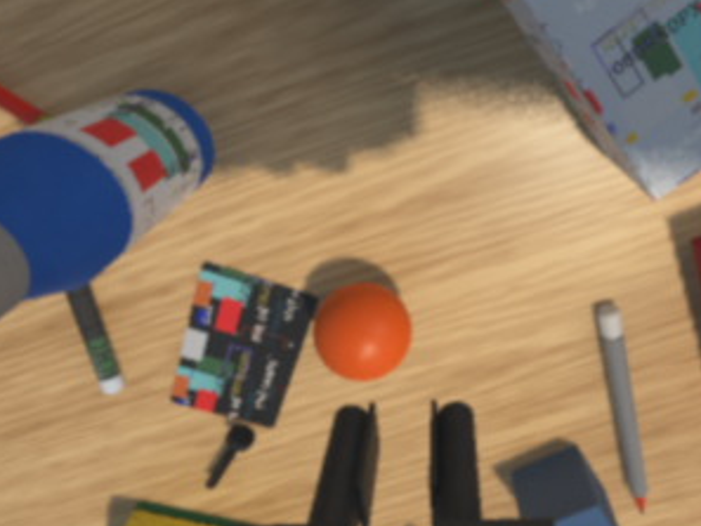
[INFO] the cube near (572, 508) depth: 257 mm
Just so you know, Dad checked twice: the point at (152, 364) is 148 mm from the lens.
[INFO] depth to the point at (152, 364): 148 mm
